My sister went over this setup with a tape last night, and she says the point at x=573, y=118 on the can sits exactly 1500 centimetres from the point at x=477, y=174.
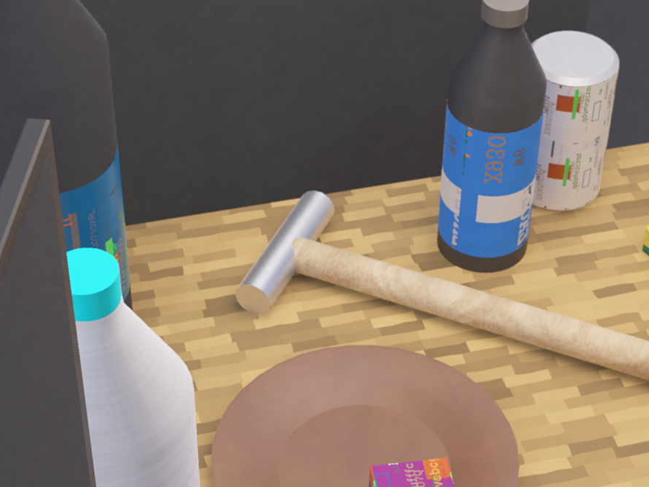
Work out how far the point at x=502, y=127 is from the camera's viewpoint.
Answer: Around 108.5 centimetres.
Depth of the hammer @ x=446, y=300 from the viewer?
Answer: Around 111.9 centimetres.
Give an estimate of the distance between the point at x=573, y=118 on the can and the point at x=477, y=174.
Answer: I think there's been a mix-up: it looks like 9.6 centimetres, not 1500 centimetres.
